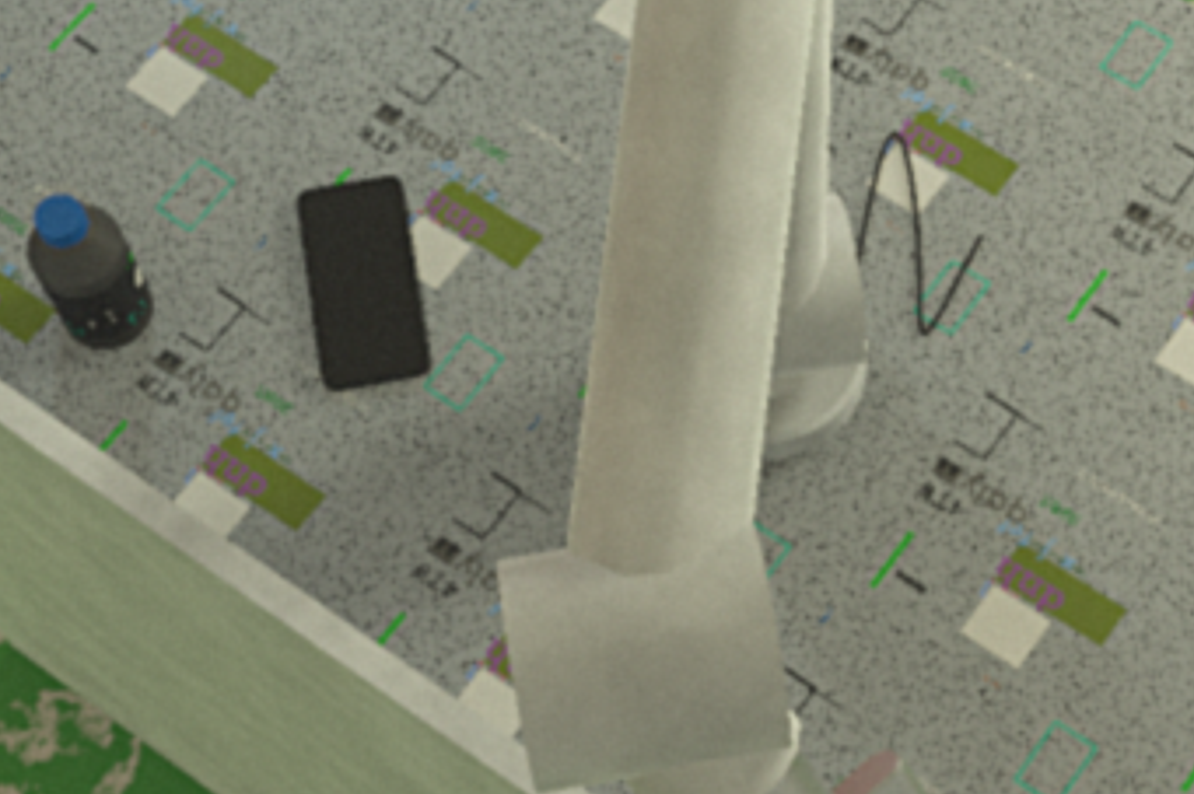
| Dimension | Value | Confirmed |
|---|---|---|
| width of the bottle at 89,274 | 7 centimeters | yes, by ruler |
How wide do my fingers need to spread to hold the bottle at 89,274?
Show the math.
Physical span ≈ 7.0 cm (as stated)
No estimate is needed, so the answer is 7.0 cm.
